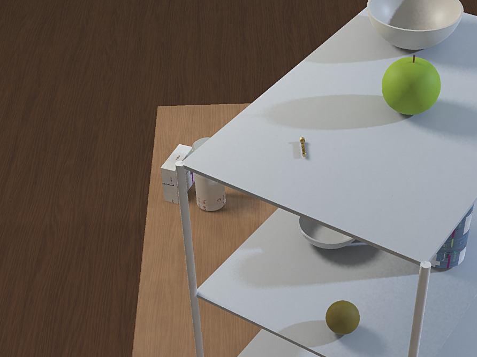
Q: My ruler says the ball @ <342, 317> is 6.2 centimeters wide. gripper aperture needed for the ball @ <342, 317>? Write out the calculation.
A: Physical size ≈ 6.2 cm (as stated)
Answer: 6.2 cm
